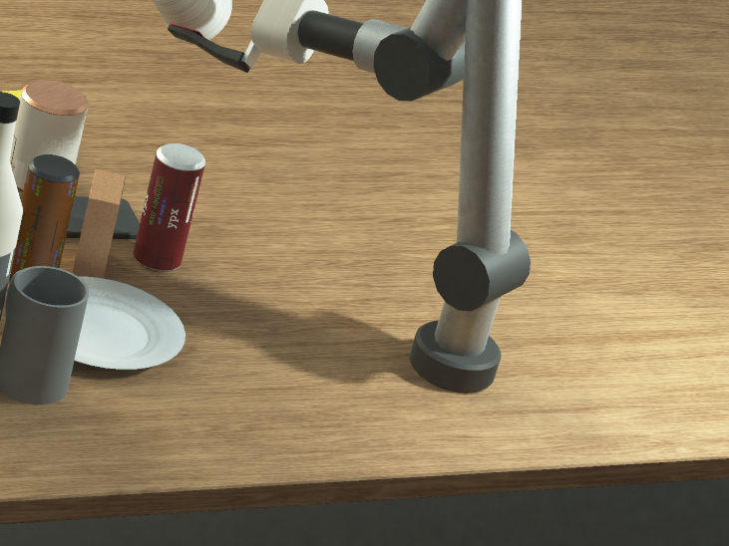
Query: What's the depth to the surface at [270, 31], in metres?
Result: 2.97 m
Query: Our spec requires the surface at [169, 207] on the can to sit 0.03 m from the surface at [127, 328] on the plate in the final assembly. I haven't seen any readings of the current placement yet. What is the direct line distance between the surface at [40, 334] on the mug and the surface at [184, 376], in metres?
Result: 0.2 m
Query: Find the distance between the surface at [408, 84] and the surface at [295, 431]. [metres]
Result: 0.37 m
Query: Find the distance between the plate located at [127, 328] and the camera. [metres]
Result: 2.91 m
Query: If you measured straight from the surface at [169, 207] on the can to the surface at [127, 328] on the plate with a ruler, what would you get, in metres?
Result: 0.15 m
